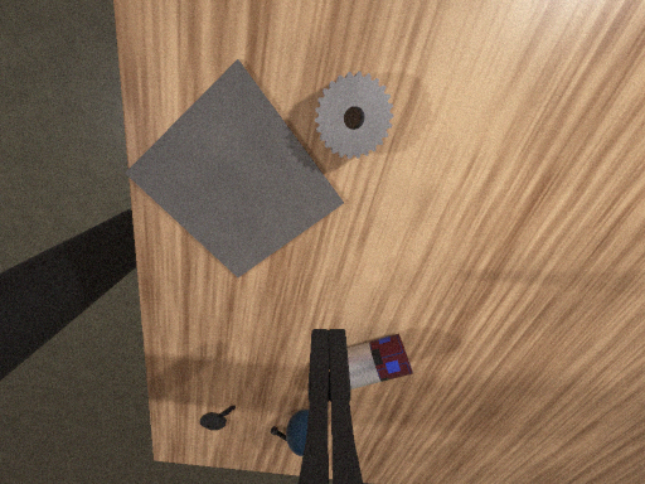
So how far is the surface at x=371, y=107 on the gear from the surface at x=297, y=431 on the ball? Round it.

Taking depth into account, the surface at x=371, y=107 on the gear and the surface at x=297, y=431 on the ball are 29cm apart.

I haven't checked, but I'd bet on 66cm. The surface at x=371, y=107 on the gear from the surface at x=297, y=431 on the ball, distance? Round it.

Measured point to point, the surface at x=371, y=107 on the gear and the surface at x=297, y=431 on the ball are 29cm apart.

